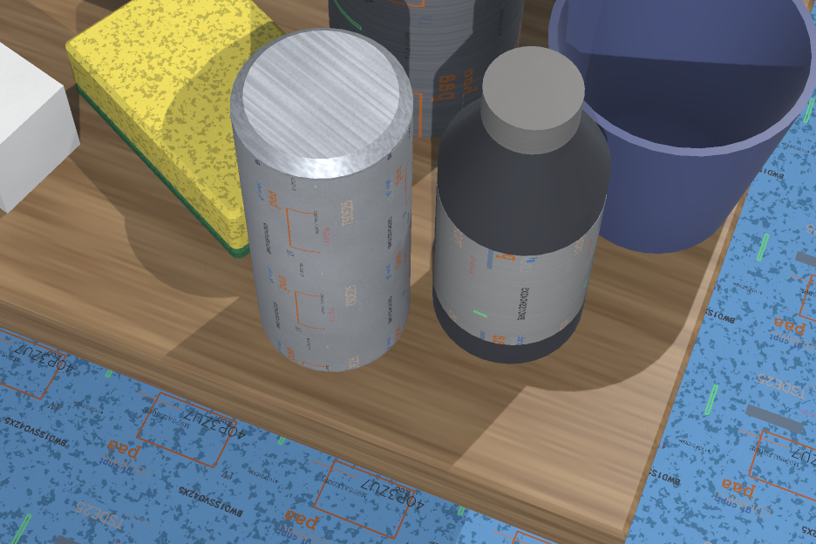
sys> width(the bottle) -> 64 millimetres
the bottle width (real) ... 64 millimetres
